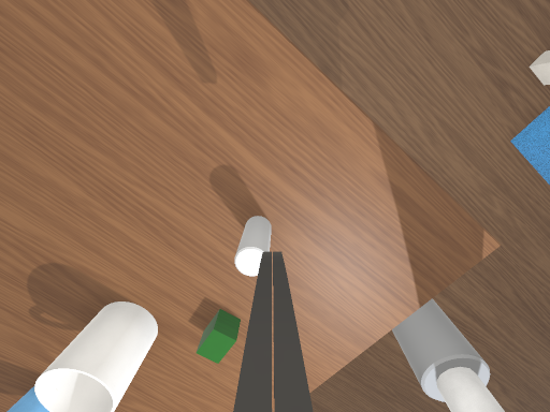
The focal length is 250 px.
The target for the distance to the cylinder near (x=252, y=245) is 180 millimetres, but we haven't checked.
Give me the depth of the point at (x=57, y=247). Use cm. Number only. 30.8
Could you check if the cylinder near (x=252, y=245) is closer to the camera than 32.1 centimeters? yes
